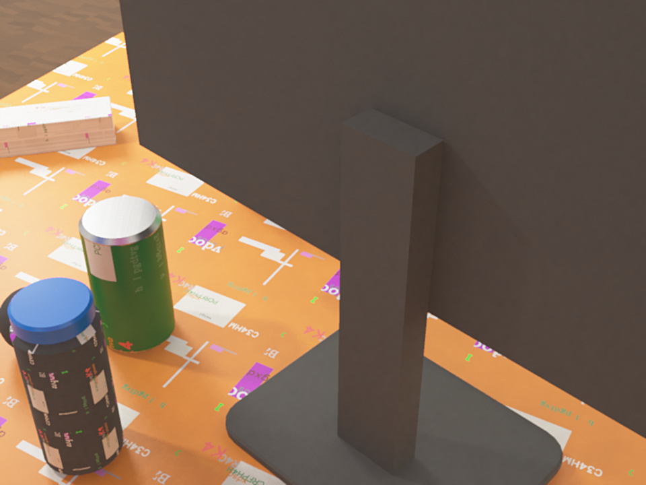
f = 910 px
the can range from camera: 72.2 centimetres.
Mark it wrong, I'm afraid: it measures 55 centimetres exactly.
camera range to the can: 55 centimetres.
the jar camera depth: 46.3 centimetres.
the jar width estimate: 4.4 centimetres.
